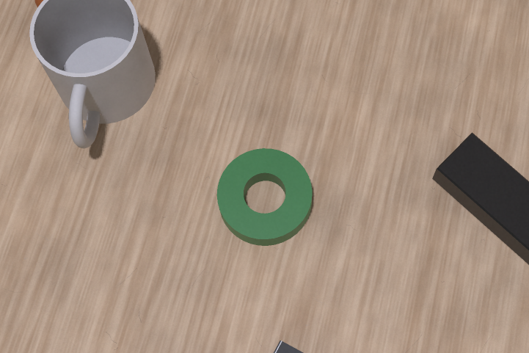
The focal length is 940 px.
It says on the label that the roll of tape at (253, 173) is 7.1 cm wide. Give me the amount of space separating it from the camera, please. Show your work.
True size ≈ 7.1 cm (your figure)
Edge pixels: (217, 197), (311, 197)
Size in the image = 311 - 217 = 94 px
Distance from the camera = focal length × true size / size in the image = 940 × 7.1 / 94 = 71.0 cm
